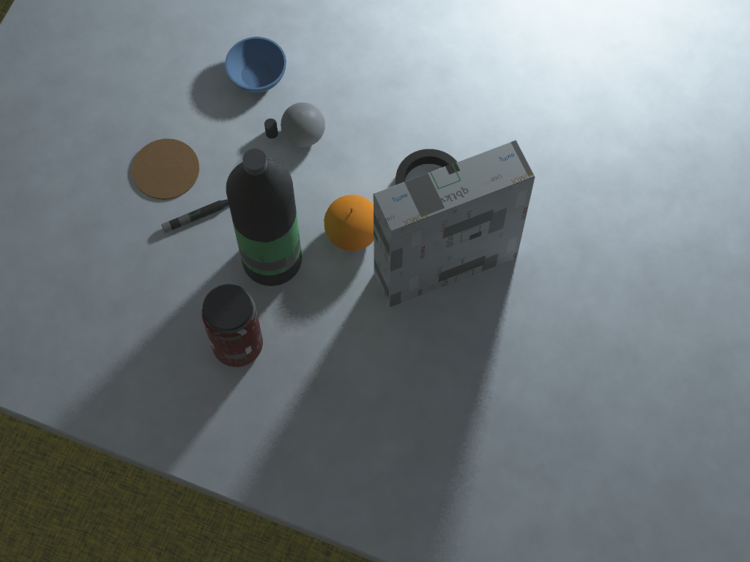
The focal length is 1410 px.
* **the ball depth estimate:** 2.07 m
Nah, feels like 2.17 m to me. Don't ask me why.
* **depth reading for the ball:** 2.07 m
